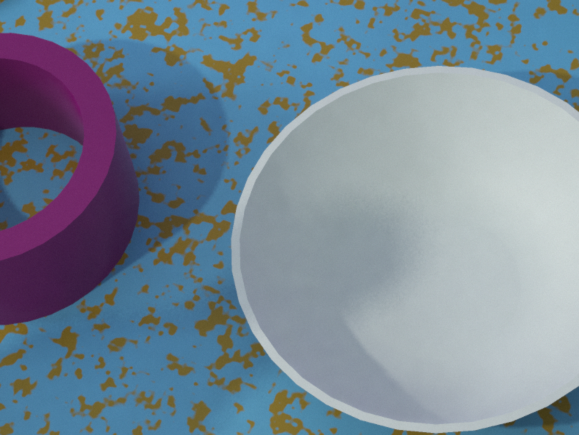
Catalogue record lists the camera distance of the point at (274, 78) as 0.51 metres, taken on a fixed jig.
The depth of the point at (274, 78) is 0.51 metres.
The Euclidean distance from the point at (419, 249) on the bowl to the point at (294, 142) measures 0.05 metres.
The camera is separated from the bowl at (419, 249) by 0.47 metres.
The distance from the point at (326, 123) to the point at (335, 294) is 0.05 metres.
